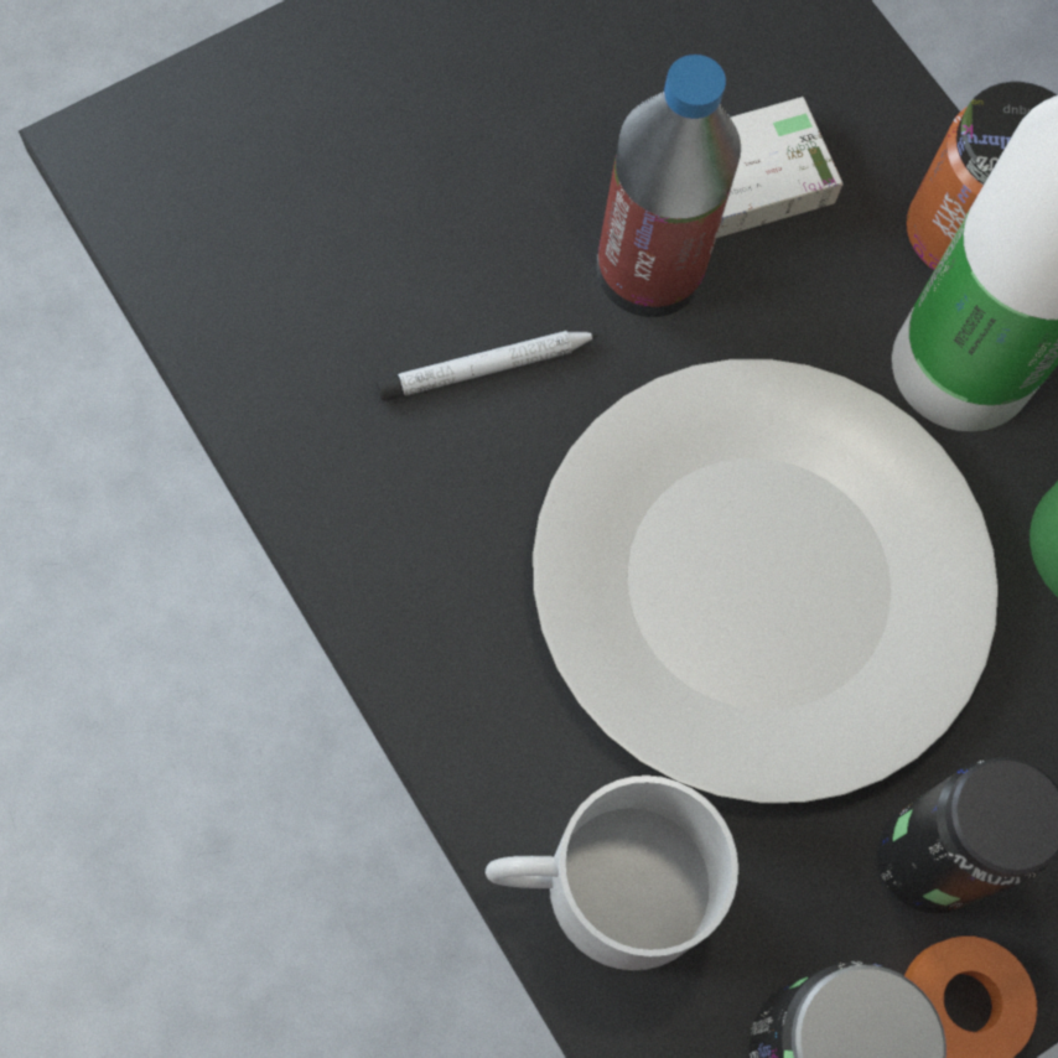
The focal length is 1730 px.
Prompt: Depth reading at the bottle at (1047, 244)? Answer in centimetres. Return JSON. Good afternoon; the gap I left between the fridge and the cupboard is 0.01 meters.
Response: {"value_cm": 84.6}

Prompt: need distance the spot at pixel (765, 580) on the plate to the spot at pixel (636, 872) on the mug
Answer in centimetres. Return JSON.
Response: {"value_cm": 18.9}

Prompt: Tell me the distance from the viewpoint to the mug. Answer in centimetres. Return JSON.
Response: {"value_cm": 95.9}

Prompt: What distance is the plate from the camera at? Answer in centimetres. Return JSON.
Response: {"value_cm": 101.5}

